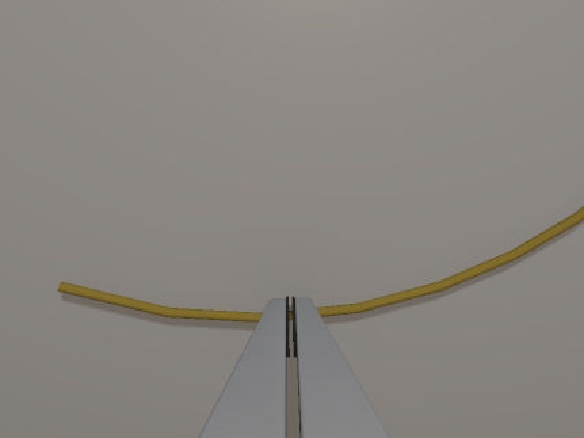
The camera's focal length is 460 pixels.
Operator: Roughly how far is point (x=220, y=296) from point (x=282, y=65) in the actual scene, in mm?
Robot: 76
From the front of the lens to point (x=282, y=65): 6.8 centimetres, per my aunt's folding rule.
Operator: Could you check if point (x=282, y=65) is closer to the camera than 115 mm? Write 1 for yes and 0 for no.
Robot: 1
